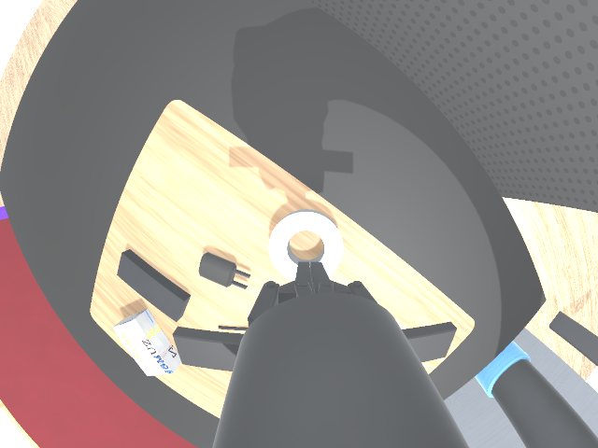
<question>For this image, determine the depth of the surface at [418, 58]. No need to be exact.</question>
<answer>Around 37 cm.</answer>
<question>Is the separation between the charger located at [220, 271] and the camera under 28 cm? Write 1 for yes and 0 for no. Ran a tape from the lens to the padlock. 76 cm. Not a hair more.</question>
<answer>1.</answer>
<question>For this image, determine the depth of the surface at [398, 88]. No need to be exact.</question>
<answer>Around 19 cm.</answer>
